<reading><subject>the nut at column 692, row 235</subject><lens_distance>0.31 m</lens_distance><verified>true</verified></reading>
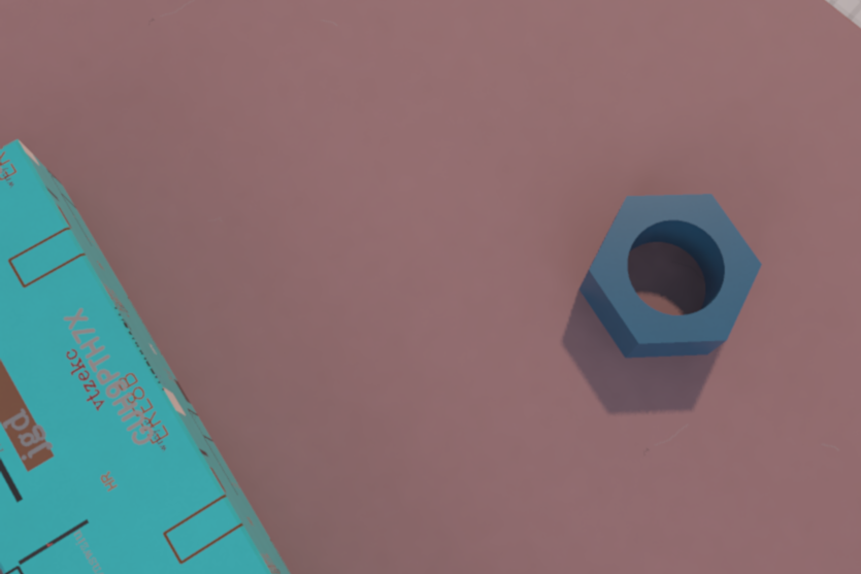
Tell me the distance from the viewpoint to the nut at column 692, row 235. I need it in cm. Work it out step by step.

Distance from the camera = 31.0 cm (your figure)
So the depth is 31.0 cm.
